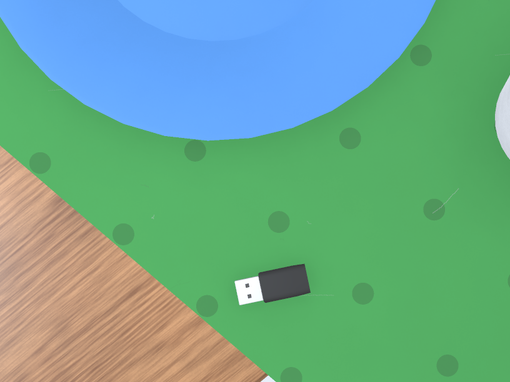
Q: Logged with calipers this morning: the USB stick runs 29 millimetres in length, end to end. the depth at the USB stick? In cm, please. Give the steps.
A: Physical span = 2.9 cm (as stated)
Endpoints: (236, 293), (307, 278)
Apparent span = √((307 - 236)² + (293 - 278)²) = 73 px
Focal length ≈ 880 px
Depth = focal length · physical span / apparent span = 880 · 2.9 / 73 = 35.0 cm
